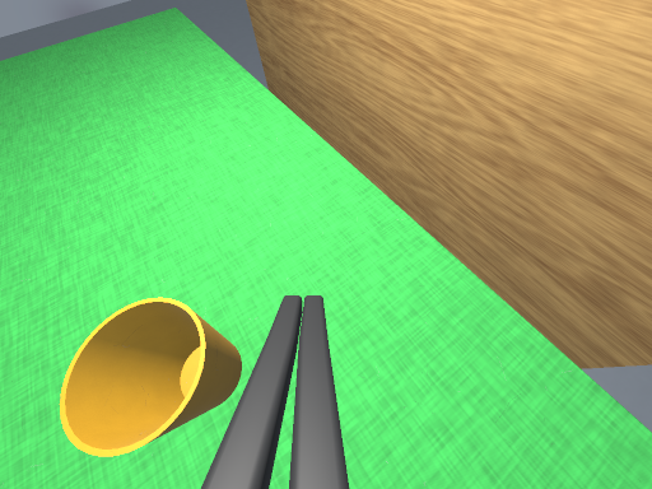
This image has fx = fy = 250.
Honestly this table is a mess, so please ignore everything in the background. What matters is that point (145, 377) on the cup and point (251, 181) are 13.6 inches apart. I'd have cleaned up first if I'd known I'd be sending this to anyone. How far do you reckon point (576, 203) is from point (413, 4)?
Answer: 20.5 inches
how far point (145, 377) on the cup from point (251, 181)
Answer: 13.6 inches
